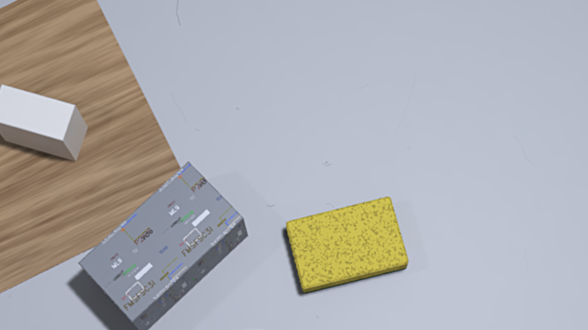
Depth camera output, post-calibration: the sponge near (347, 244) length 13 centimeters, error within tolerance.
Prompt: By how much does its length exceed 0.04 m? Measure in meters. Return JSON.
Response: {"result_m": 0.09}

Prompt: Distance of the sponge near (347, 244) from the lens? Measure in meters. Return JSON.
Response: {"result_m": 1.73}

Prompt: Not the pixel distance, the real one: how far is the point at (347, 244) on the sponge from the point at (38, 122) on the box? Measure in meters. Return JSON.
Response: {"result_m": 0.4}

